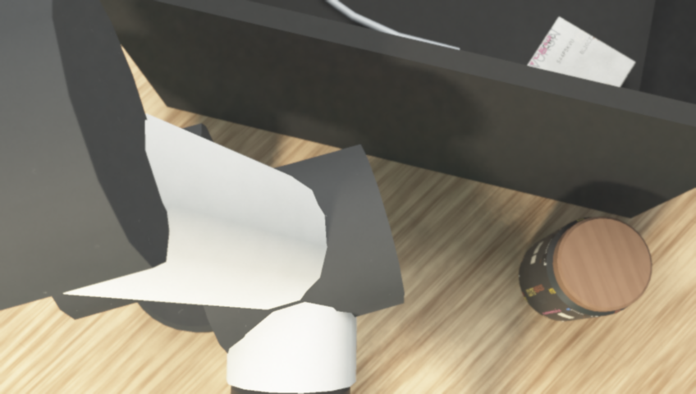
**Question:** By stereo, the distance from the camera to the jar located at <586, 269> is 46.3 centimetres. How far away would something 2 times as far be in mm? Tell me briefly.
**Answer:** That would be 926 millimetres.

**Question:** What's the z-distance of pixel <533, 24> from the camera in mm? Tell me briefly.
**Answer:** The camera is 605 millimetres from pixel <533, 24>.

